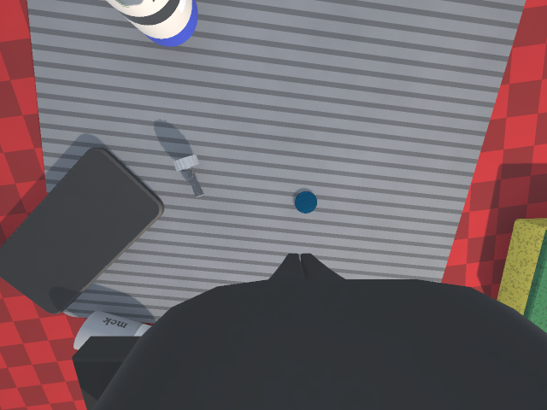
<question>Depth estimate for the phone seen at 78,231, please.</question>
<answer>8.4 inches</answer>
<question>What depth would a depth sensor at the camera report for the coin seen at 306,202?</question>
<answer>8.6 inches</answer>
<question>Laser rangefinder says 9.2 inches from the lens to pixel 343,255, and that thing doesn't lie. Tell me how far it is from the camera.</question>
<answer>9.2 inches</answer>
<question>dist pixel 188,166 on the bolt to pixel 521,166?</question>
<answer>11.2 inches</answer>
